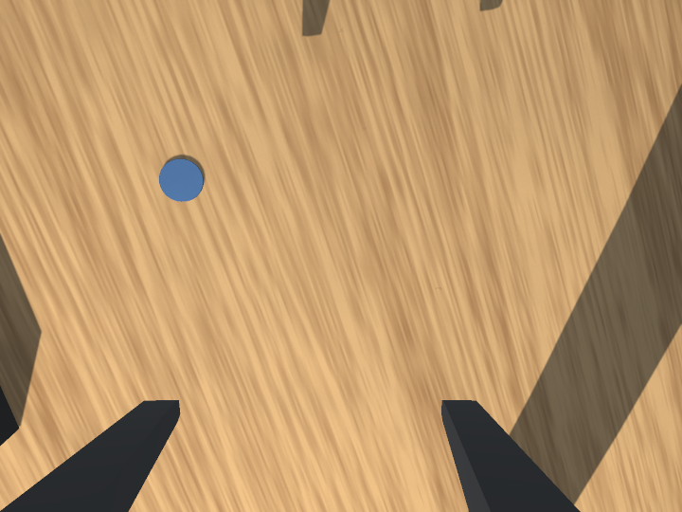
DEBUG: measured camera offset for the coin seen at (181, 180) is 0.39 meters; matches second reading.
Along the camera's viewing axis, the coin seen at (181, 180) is 0.39 meters out.
